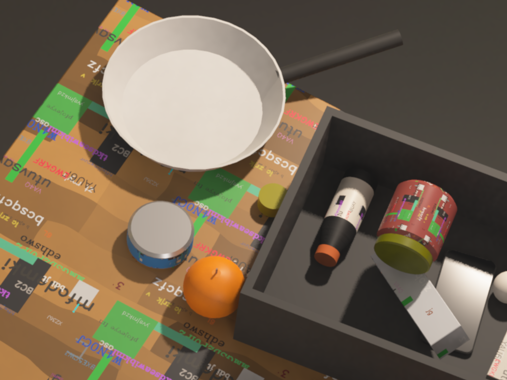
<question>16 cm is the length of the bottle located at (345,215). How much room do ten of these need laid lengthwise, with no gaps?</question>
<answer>160 cm</answer>
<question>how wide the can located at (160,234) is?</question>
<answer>about 10 cm</answer>
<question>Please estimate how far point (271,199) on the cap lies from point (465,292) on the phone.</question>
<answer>about 32 cm</answer>
